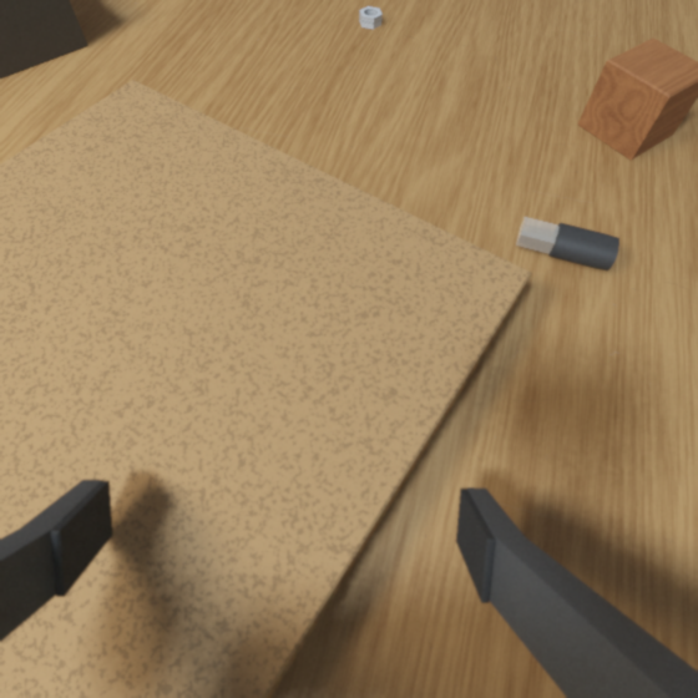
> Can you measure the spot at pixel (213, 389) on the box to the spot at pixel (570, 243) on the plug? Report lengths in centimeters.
Around 15.9 cm.
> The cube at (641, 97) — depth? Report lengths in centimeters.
It's 23.8 cm away.
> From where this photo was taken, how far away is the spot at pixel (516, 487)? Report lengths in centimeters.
It's roughly 17.1 cm from the lens.
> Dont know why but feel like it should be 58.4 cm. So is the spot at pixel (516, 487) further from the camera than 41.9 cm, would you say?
no
